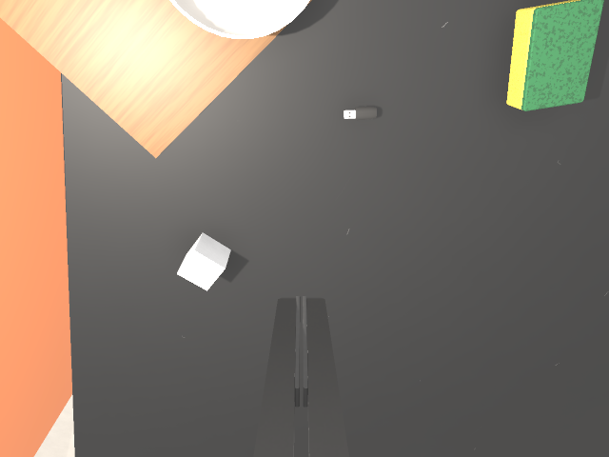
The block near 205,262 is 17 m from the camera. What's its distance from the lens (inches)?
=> Roughly 17 inches. The 17 m figure must have the wrong number or unit.
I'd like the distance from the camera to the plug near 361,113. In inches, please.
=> 15 inches
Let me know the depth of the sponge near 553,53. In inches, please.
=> 13.1 inches
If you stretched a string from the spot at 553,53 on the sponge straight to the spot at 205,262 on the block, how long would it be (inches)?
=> 16.1 inches
